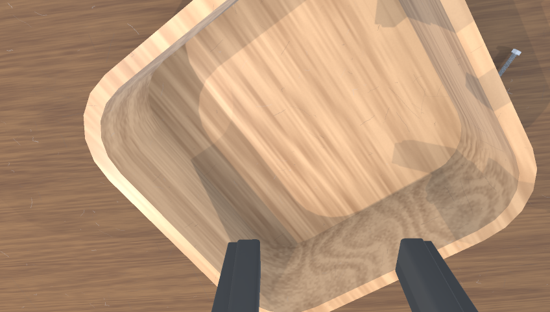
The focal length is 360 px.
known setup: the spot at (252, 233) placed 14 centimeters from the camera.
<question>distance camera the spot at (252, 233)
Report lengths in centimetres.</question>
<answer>14 centimetres from the camera.</answer>
